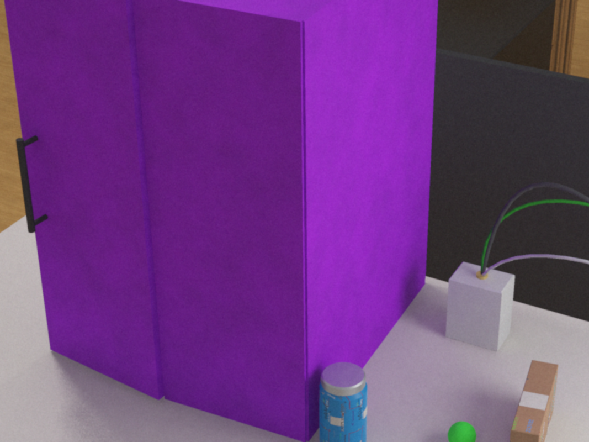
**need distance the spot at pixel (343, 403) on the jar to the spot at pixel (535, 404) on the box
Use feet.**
0.9

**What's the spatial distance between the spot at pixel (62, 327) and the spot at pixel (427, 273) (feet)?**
2.7

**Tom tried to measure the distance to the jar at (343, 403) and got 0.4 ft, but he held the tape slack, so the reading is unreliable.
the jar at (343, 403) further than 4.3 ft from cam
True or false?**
True.

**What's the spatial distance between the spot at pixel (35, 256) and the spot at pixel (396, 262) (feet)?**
2.2

